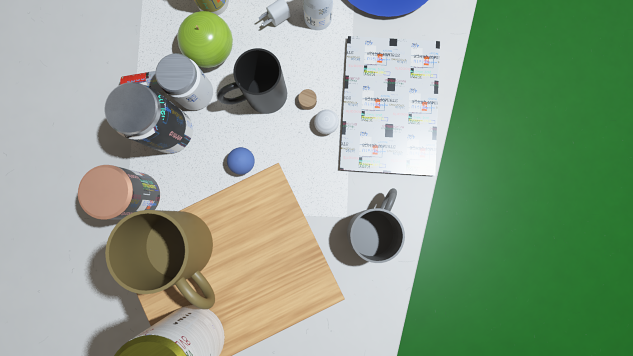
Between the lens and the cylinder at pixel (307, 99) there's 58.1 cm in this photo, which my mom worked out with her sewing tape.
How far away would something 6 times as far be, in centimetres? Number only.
348.6
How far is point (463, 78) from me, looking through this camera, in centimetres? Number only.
128.9
